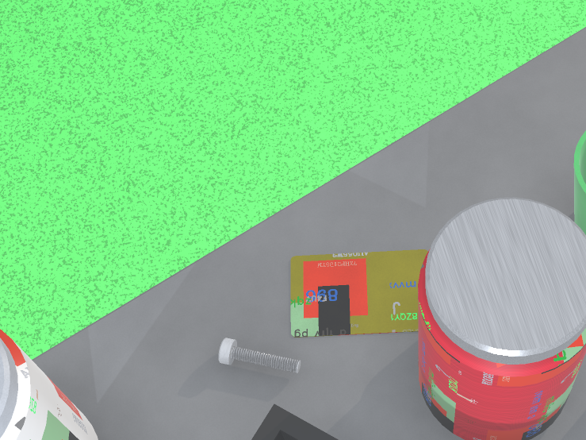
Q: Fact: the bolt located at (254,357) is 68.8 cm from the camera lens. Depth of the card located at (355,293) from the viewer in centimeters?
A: The camera is 71.2 cm from the card located at (355,293).
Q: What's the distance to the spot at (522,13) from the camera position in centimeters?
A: That's 194.1 cm.
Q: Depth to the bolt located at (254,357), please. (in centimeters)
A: I'll go with the given 68.8 cm.
